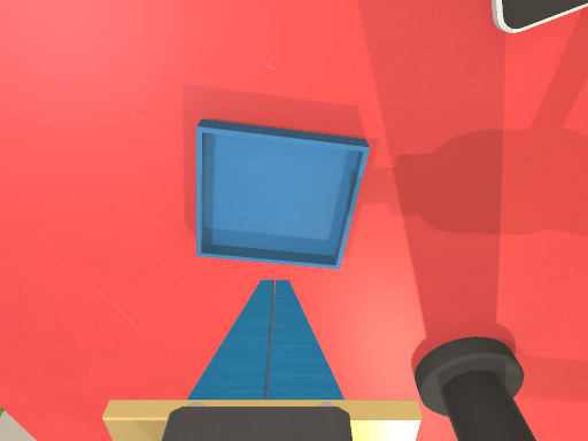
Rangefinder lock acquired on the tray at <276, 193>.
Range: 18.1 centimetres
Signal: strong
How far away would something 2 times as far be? 36.2 centimetres.
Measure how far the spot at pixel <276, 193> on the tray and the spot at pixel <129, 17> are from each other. About 9.1 centimetres.
